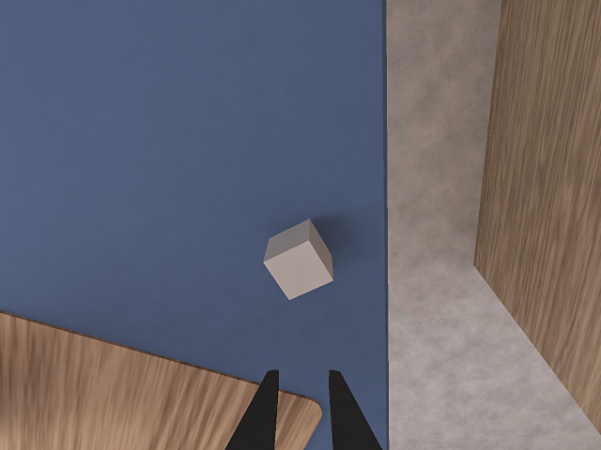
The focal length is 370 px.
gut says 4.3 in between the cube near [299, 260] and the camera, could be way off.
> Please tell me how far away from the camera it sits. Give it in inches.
6
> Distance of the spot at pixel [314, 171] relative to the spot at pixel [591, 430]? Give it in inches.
55.9
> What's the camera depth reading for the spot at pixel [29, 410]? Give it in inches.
9
